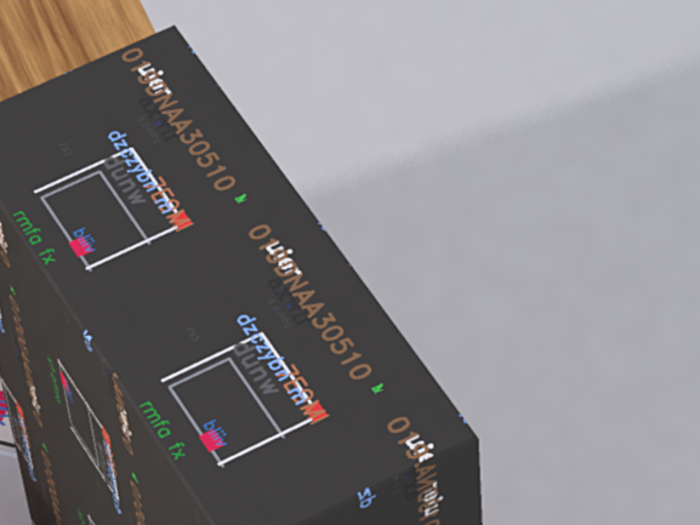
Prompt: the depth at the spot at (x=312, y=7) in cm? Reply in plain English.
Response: It's roughly 235.5 cm from the lens.

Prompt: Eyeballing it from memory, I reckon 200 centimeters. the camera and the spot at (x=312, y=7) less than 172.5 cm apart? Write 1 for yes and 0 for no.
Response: 0

